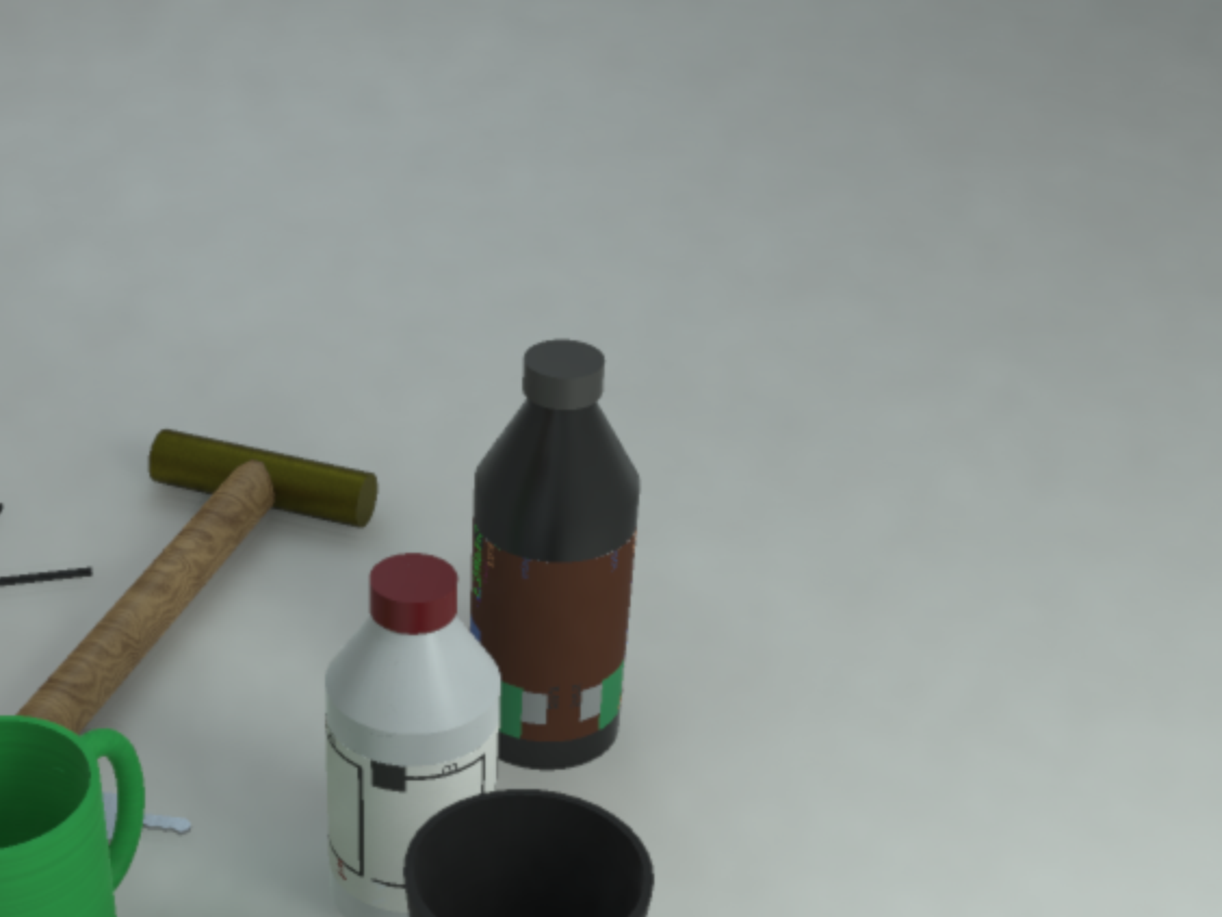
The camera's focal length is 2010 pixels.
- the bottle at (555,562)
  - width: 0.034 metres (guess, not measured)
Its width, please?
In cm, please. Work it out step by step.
Depth: about 77.0 cm
Opposite edges: (473, 550), (633, 559)
Size in the image = sqrt((633 - 473)^2 + (559 - 550)^2) = 160 px
Real size = depth * size in the image / focal length = 77.0 * 160 / 2010 = 6.1 cm
